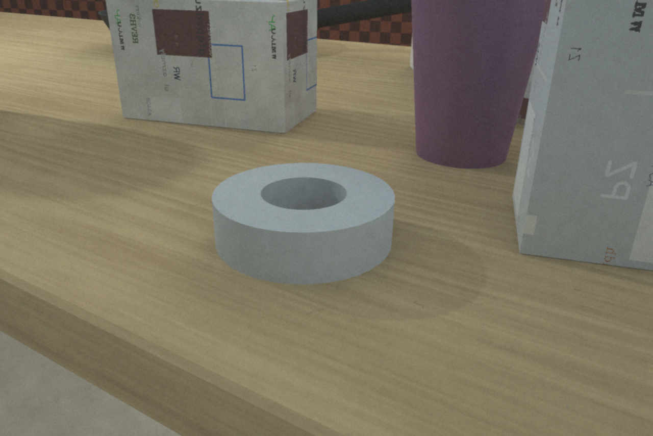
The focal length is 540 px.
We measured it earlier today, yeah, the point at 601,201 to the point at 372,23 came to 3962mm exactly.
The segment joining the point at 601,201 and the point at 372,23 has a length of 3962mm.
